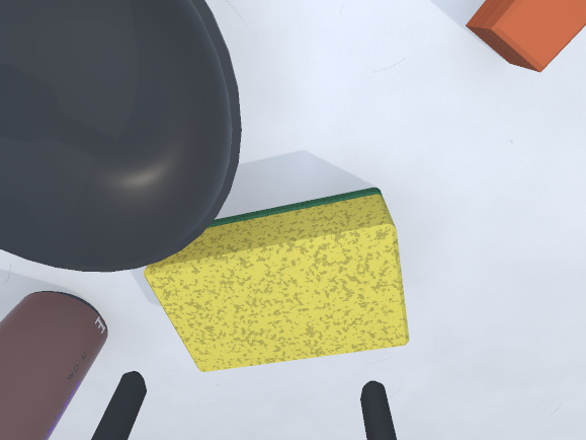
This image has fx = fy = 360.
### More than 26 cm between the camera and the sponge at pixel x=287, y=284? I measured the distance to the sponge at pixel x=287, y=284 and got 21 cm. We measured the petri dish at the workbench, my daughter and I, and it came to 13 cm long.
no

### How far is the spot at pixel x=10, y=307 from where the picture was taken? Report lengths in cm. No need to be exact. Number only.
30

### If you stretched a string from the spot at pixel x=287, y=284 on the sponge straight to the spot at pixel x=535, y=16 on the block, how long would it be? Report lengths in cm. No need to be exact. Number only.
17

